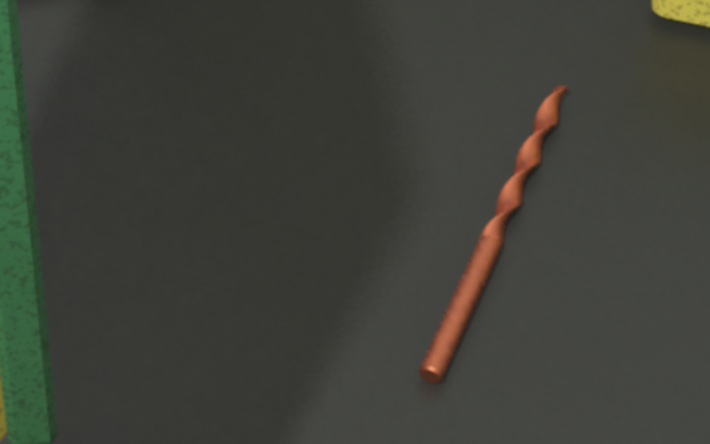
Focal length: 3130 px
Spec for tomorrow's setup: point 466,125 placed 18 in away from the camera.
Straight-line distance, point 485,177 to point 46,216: 2.9 in.
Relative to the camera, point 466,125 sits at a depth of 21 in.
